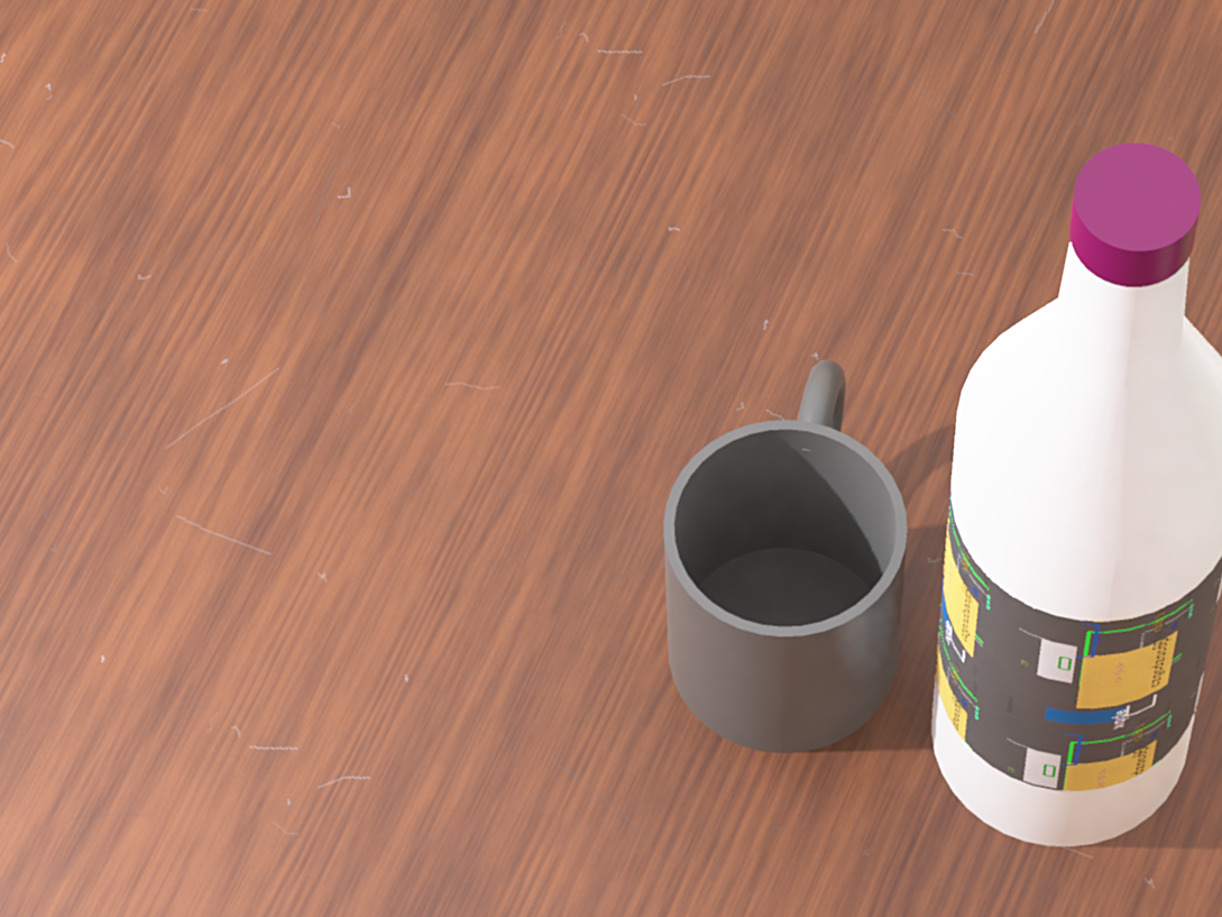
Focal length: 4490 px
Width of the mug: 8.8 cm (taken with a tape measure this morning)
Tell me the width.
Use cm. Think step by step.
True size = 8.8 cm (as stated)
There's nothing to calculate: the width is 8.8 cm.
